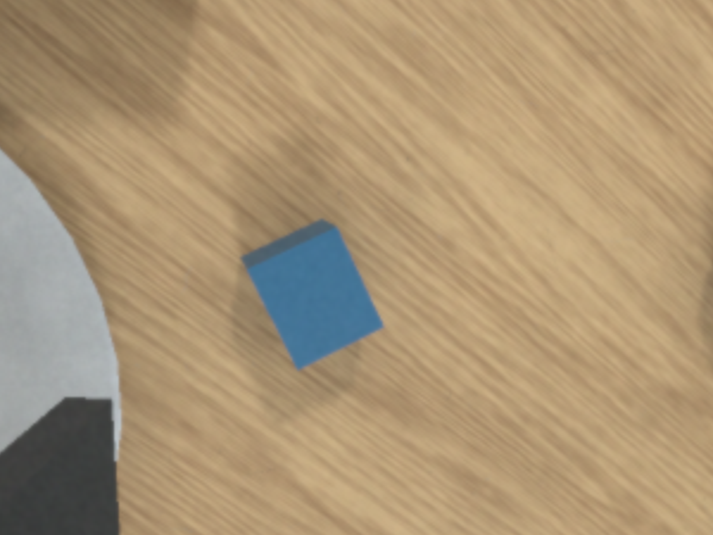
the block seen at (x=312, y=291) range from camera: 12.4 in
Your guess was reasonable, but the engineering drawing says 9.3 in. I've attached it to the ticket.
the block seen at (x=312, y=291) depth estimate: 9.3 in
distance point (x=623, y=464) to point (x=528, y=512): 1.3 in
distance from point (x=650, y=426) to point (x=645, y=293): 1.7 in
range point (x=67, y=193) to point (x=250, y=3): 2.6 in
